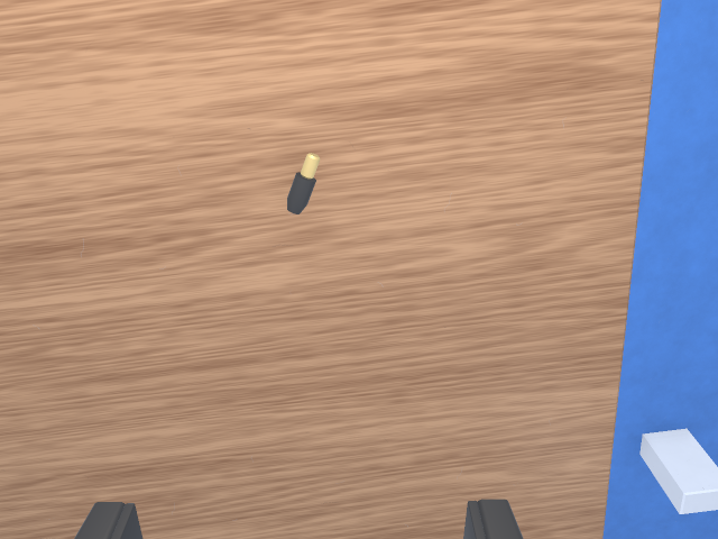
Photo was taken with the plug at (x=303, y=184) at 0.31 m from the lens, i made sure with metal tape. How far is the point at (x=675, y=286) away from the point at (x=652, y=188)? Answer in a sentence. From the point at (x=675, y=286) to the point at (x=652, y=188) it is 0.25 m.
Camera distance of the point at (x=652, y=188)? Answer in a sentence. The camera is separated from the point at (x=652, y=188) by 1.21 m.
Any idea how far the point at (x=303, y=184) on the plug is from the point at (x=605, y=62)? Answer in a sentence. A string stretched from the point at (x=303, y=184) on the plug to the point at (x=605, y=62) would measure 0.16 m.
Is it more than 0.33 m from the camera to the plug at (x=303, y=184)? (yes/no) No.
